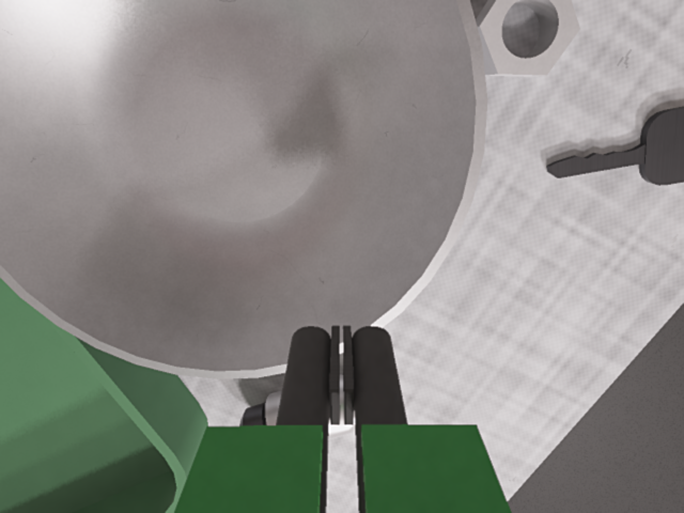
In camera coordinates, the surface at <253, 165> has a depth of 15 centimeters.
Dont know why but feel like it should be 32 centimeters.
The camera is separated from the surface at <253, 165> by 15 centimeters.
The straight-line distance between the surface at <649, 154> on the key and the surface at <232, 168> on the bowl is 14 centimeters.
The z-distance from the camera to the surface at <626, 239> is 17 centimeters.
